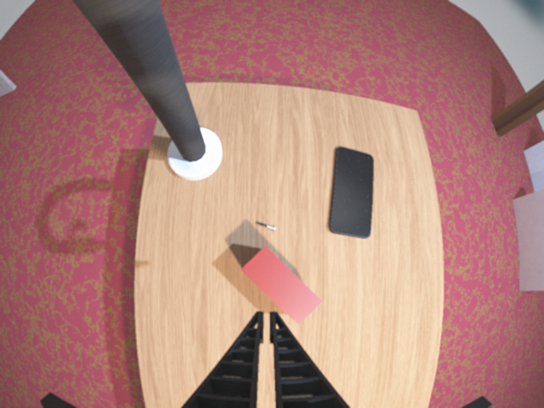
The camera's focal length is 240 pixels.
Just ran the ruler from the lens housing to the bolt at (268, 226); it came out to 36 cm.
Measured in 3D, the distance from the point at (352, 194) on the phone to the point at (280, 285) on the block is 20 cm.
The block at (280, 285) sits 28.2 cm from the camera.
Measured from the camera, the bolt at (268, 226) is 36 cm away.
